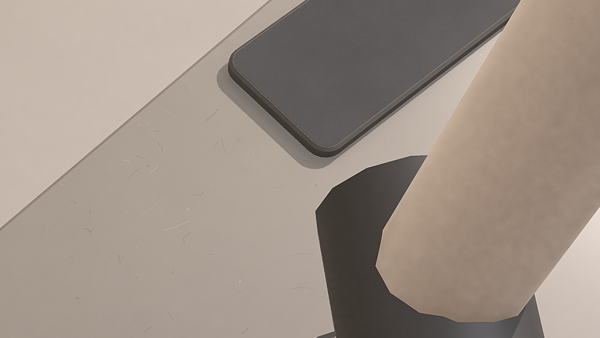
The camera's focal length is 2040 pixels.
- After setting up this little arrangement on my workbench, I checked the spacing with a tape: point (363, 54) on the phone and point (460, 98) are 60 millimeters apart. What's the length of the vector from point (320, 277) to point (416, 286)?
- 253 millimeters
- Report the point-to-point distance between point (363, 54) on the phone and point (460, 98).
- 60 millimeters
